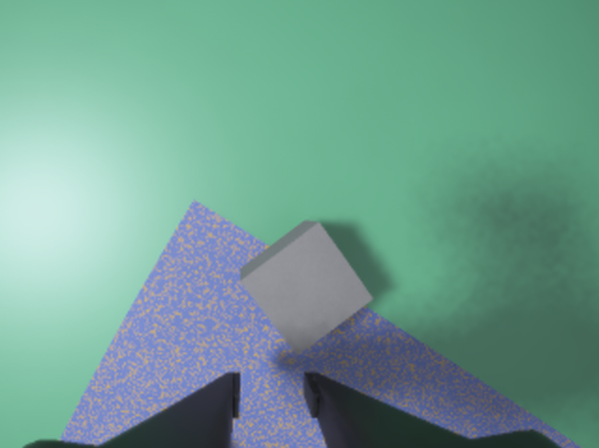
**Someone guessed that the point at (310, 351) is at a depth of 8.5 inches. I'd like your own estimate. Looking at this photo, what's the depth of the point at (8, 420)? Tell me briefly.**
5.7 inches or so.

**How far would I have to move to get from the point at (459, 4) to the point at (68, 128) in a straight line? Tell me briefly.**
Around 6.9 inches.

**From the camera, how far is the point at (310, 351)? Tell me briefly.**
Roughly 6.4 inches.

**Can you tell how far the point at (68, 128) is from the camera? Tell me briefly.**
Maybe 5.8 inches.

